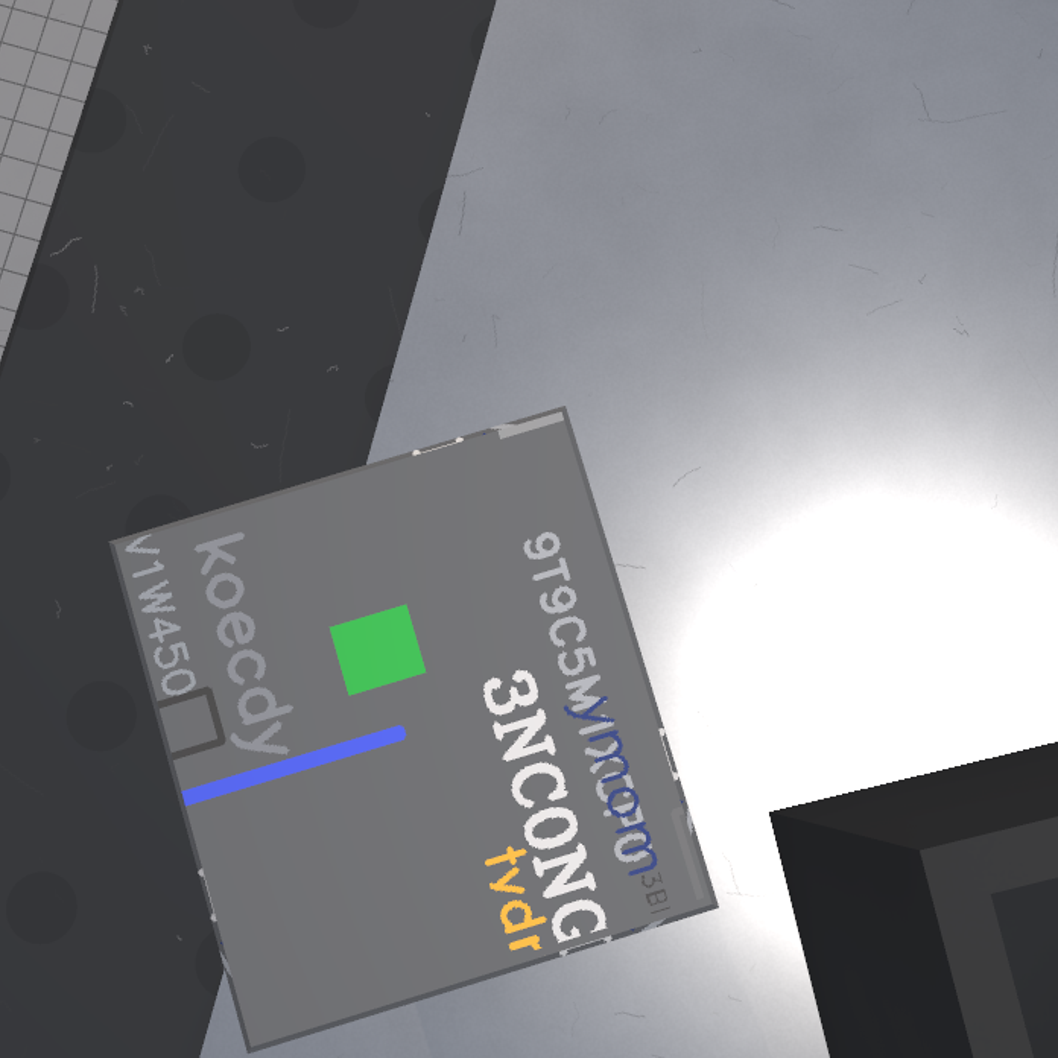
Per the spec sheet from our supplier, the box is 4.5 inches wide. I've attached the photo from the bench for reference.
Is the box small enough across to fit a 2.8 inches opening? no
